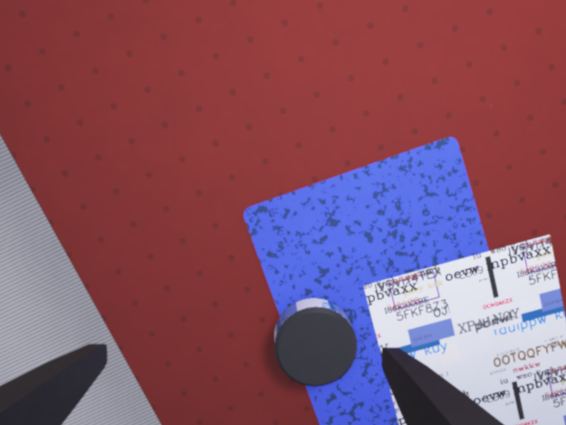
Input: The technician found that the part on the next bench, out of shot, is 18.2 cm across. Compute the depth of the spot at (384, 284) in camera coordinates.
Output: 38.6 cm.
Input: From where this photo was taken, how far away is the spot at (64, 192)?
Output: 37 cm.
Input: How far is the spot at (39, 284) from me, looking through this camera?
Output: 106.1 cm.
